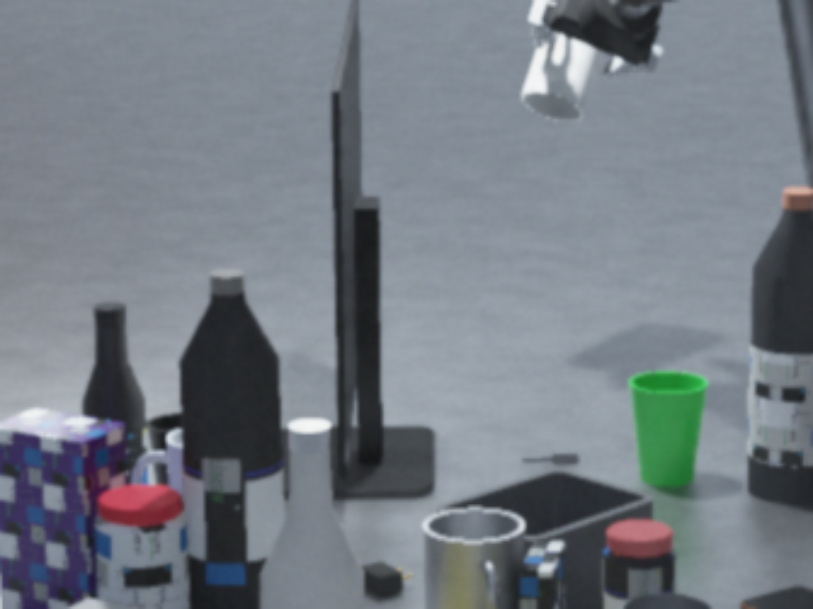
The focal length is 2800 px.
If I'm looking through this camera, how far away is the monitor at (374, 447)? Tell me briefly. Along the camera's viewing axis, the monitor at (374, 447) is 2.88 meters out.
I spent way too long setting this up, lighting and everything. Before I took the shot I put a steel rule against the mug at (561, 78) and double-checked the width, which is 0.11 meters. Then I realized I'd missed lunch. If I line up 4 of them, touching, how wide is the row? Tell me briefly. Going by the figure you gave, it's 0.44 meters.
